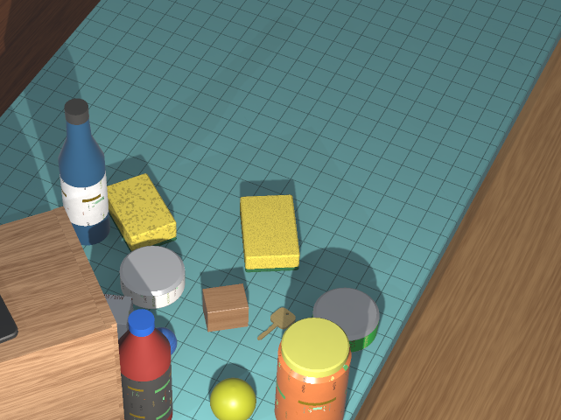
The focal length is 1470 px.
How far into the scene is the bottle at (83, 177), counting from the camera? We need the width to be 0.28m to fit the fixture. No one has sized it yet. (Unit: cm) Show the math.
Actual size ≈ 5.8 cm
Endpoints: (60, 173), (105, 169)
Size in the image = √((105 - 60)² + (173 - 169)²) = 45 px
Depth = focal length × actual size / size in the image = 1470 × 5.8 / 45 = 189.5 cm
